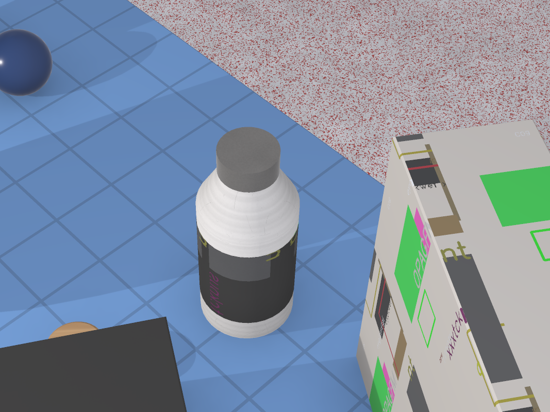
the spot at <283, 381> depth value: 521 mm
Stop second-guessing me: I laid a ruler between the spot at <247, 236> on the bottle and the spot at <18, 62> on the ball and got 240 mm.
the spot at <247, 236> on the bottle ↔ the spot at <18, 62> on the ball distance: 240 mm
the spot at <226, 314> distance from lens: 535 mm
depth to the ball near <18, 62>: 637 mm
